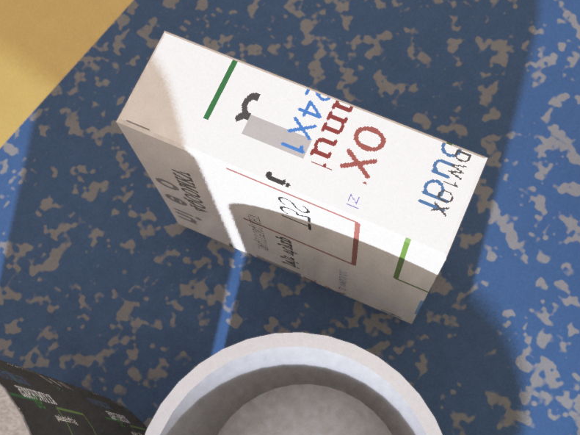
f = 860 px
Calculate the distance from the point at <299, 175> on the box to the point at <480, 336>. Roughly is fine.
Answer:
They're about 10 centimeters apart.
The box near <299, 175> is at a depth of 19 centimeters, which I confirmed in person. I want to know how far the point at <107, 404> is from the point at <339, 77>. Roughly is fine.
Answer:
It comes to 13 centimeters.
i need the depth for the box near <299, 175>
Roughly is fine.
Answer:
It's 19 centimeters away.
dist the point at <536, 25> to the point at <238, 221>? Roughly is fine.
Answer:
Straight line: 13 centimeters.
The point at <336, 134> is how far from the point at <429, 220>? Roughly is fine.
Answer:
It comes to 3 centimeters.
